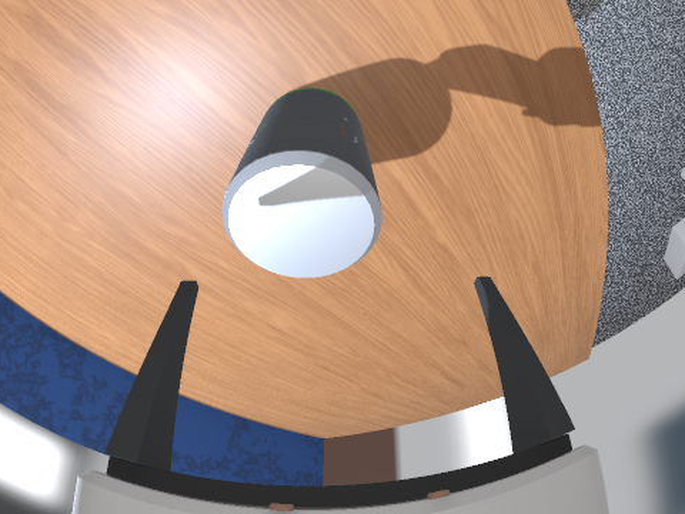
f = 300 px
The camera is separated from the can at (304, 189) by 0.12m.
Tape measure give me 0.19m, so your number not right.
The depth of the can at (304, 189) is 0.19m.
